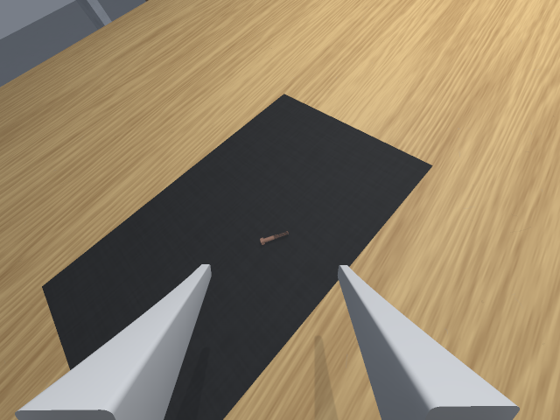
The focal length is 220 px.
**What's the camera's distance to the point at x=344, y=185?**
Approximately 22.6 centimeters

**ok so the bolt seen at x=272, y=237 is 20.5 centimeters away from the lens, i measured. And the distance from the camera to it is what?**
20.5 centimeters

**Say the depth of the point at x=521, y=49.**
Approximately 28.4 centimeters

